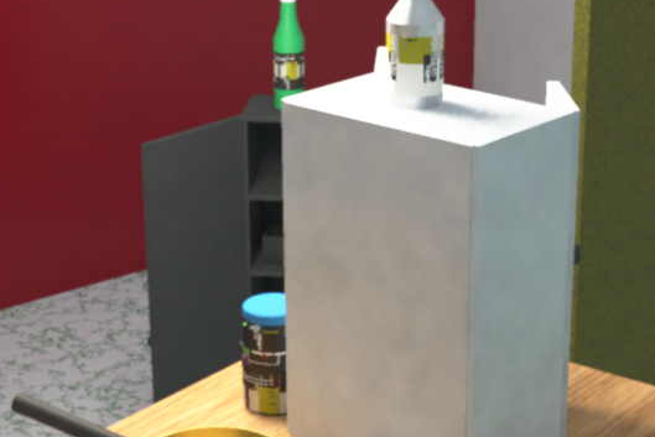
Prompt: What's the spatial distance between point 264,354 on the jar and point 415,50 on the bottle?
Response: 1.5 ft

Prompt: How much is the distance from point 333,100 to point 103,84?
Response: 8.6 ft

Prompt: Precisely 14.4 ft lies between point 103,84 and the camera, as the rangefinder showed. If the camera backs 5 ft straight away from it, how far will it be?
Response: 19.4 ft

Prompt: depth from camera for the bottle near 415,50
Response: 5.9 ft

